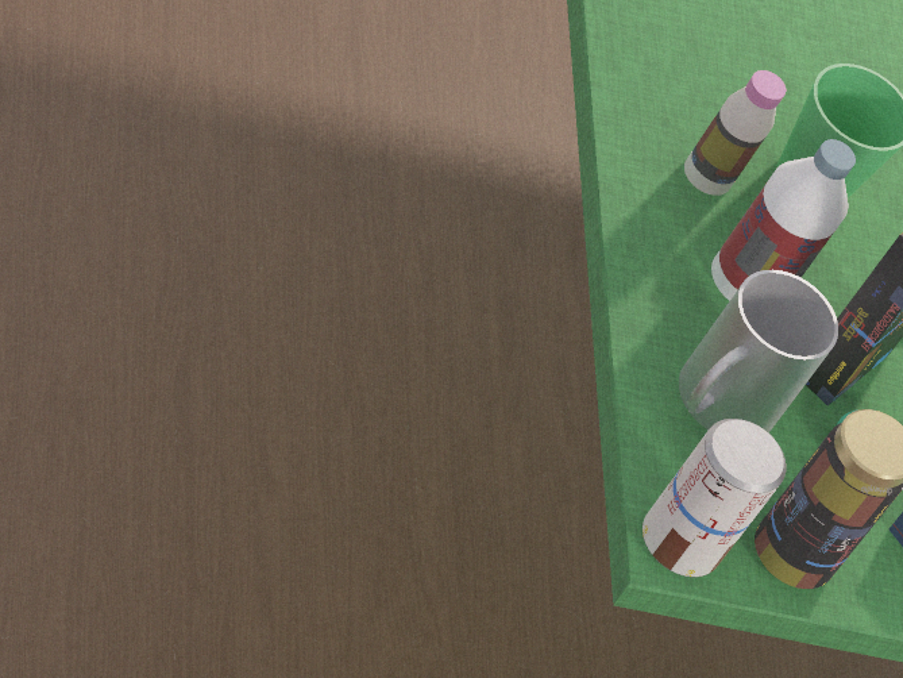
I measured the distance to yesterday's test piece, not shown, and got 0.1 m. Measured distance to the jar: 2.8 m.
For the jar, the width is 0.06 m.
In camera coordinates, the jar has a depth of 2.8 m.
